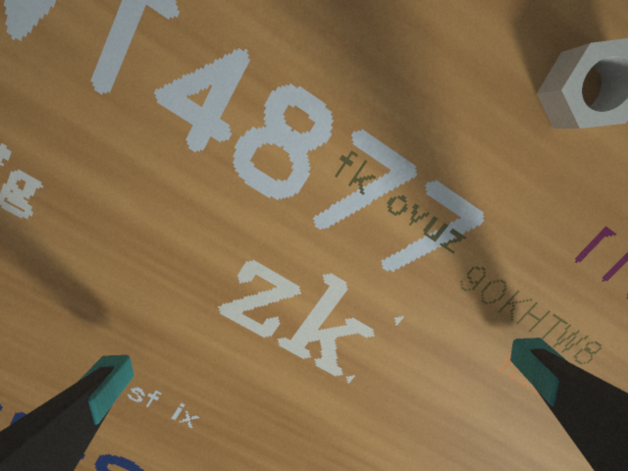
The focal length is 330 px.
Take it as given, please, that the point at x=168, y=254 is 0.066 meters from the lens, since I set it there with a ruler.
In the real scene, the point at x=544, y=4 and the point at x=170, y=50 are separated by 0.06 meters, point to point.
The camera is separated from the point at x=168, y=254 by 0.066 meters.
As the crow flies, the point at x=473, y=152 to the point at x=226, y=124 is 0.044 meters.
